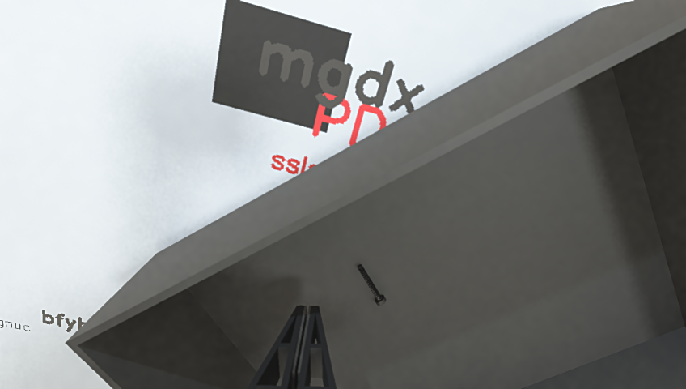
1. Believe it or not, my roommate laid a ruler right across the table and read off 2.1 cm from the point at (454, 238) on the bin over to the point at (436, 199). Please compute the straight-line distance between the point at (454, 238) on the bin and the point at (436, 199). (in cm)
2.1 cm
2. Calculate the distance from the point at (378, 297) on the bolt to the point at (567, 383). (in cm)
approximately 10.9 cm
